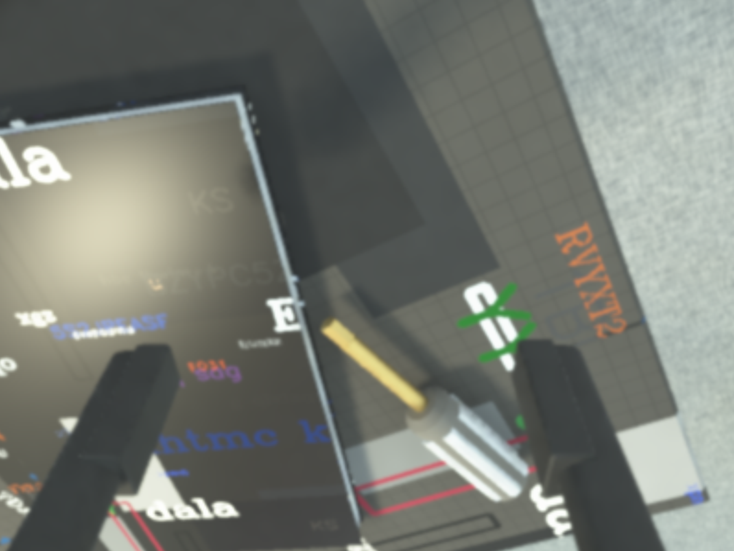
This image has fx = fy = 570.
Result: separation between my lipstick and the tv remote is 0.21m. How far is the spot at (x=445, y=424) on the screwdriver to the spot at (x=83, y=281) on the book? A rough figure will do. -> 0.13m.
